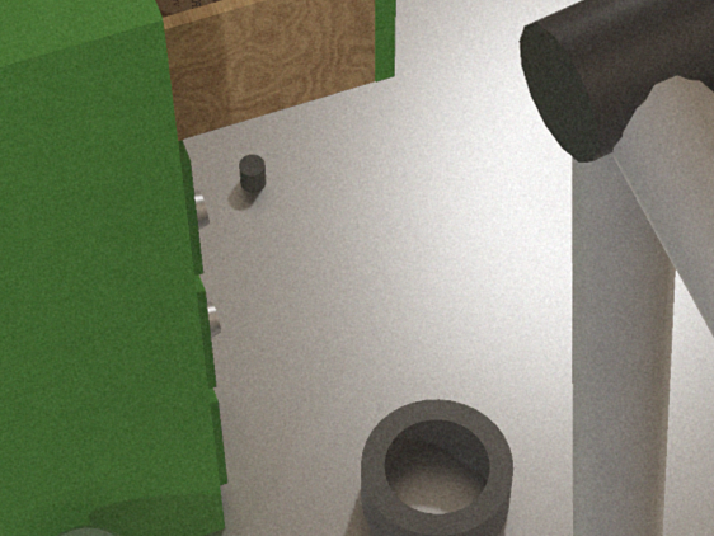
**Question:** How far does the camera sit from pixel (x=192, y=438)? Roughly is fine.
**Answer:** approx. 154 cm

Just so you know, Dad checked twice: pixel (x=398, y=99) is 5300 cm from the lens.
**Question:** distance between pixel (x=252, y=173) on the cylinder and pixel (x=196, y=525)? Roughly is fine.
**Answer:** approx. 31 cm

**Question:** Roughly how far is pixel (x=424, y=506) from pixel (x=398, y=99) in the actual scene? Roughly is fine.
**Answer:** approx. 37 cm

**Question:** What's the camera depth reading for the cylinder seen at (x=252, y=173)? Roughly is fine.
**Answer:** approx. 181 cm

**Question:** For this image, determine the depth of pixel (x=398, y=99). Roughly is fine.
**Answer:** About 188 cm, going by the photo. Is 5300 cm a typo?

